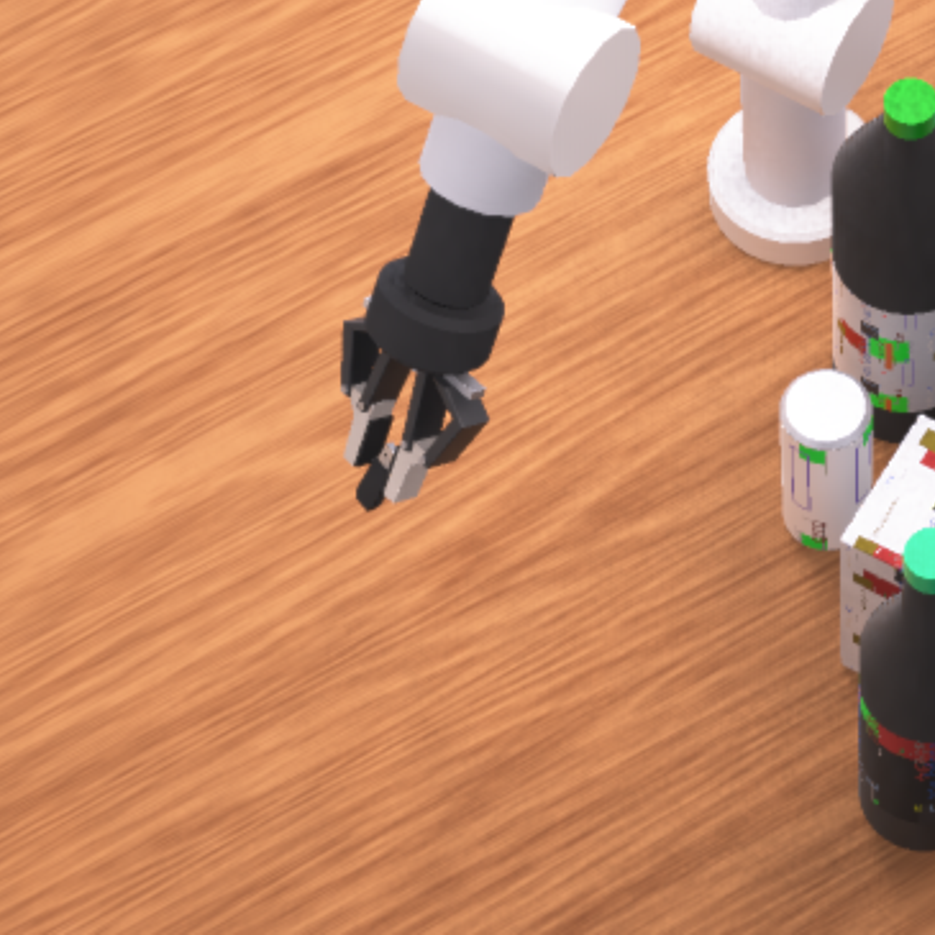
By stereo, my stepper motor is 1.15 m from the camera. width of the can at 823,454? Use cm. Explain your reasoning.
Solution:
Distance ≈ 239.3 cm
Endpoints: (782, 459), (869, 459)
Size in the image = 869 − 782 = 87 px
Focal length ≈ 4150 px
True size = distance × size in the image / focal length = 239.3 × 87 / 4150 = 5.0 cm
